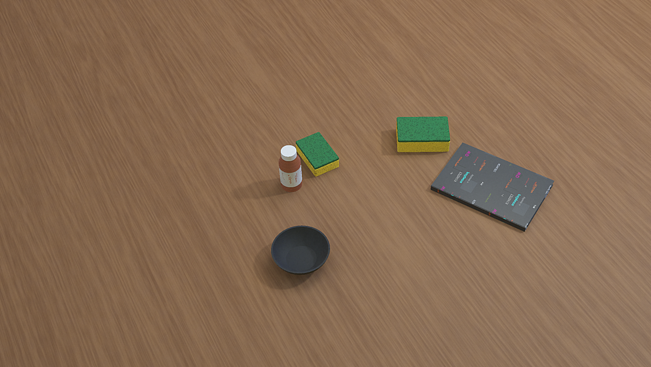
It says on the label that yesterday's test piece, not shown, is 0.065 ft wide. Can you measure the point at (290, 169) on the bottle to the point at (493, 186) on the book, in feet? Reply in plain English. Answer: I get 1.3 ft.
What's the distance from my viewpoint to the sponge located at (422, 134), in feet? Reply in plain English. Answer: 5.5 ft.
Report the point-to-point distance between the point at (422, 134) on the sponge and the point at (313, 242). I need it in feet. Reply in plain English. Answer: They're about 1.1 ft apart.
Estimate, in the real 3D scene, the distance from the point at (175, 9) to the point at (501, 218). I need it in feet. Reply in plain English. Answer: 3.2 ft
